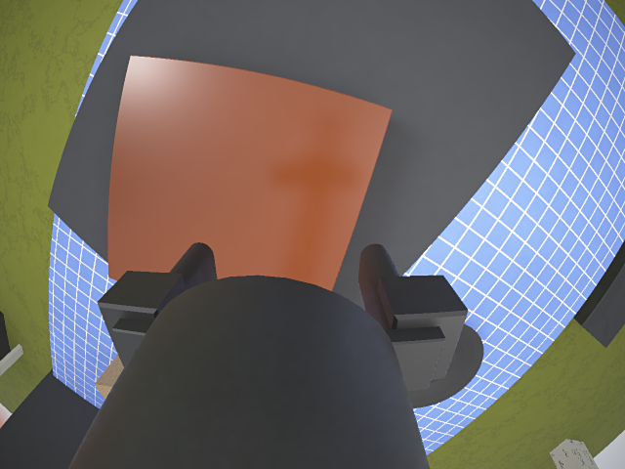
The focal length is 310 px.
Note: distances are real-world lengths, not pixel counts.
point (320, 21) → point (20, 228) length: 191.5 centimetres.
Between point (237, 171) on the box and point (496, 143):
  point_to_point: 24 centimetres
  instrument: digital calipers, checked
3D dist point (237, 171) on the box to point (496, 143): 24 centimetres.
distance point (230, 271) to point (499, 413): 202.1 centimetres.
